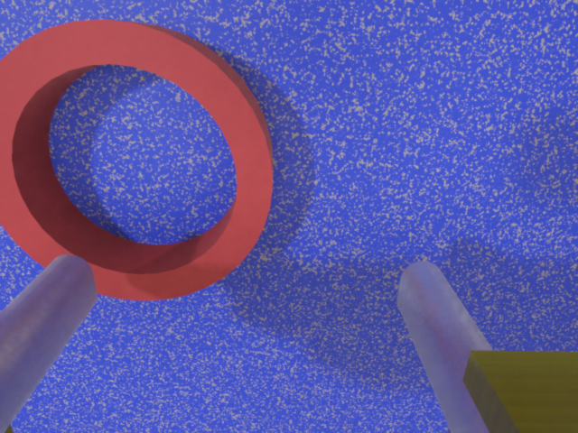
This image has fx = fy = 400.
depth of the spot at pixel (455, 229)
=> Depth: 17.8 cm.
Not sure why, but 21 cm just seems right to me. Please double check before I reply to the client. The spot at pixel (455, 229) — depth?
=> 17.8 cm.
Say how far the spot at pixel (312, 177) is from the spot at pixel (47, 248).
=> About 10.5 cm.
